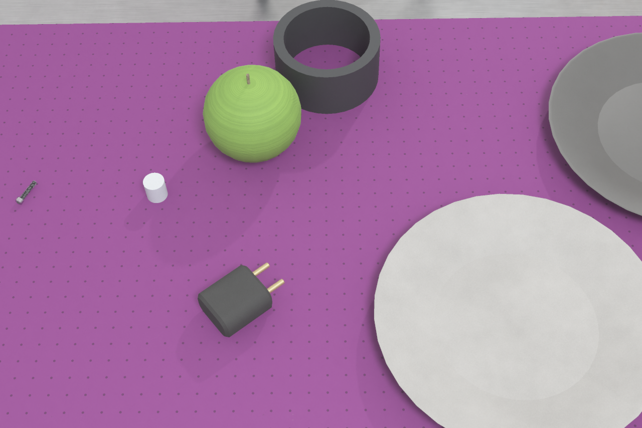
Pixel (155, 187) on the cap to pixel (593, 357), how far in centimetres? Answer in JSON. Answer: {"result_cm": 36.8}
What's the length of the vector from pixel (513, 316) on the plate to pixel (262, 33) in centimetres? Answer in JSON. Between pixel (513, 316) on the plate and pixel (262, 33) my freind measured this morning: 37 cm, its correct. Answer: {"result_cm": 37}
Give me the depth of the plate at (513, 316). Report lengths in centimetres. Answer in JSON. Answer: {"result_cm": 69.5}
